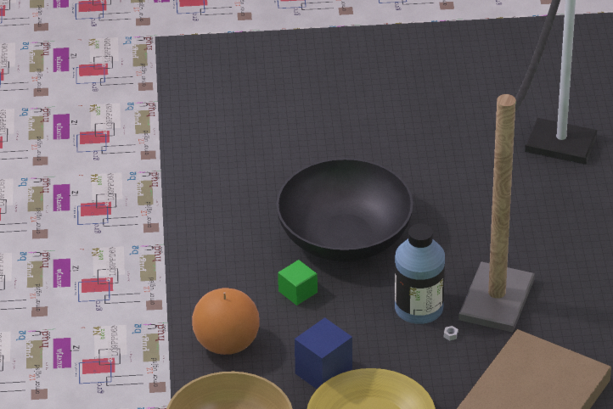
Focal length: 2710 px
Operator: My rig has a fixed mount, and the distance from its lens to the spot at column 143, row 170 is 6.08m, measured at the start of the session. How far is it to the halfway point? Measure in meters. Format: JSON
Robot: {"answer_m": 3.04}
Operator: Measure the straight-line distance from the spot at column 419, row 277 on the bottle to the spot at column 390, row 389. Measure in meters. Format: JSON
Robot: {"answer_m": 0.2}
